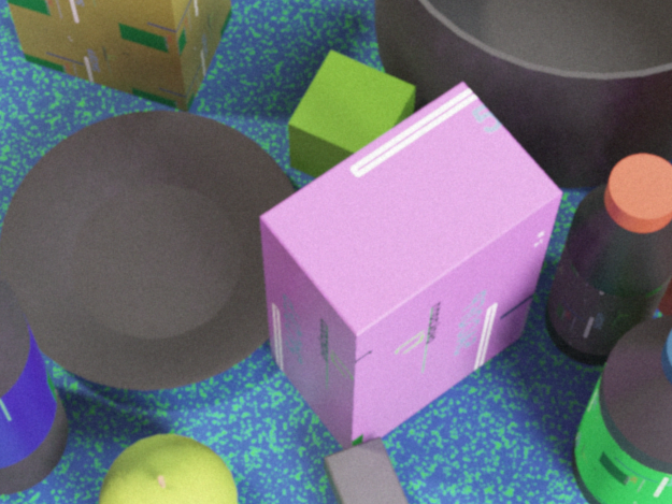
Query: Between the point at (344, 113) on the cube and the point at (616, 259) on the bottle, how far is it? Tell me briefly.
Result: Somewhere around 17 cm.
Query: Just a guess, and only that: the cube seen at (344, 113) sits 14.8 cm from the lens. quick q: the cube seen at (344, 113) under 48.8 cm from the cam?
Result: no
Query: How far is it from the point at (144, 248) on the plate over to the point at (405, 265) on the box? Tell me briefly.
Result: The distance is about 21.2 cm.
